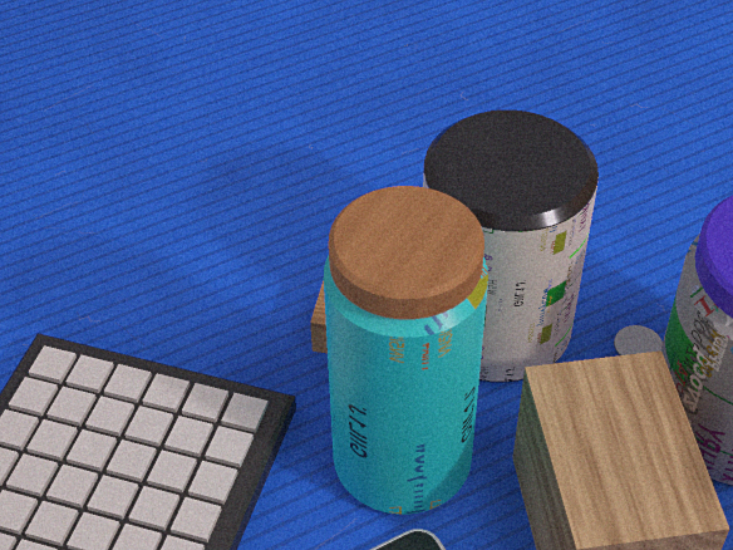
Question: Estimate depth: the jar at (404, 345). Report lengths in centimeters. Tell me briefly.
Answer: Roughly 44.5 cm.

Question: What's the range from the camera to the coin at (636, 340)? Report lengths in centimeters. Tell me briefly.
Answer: It's 59.8 cm away.

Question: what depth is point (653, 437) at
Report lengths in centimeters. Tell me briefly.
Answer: The camera is 48.3 cm from point (653, 437).

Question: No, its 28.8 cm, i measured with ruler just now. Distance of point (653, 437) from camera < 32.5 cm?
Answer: Yep

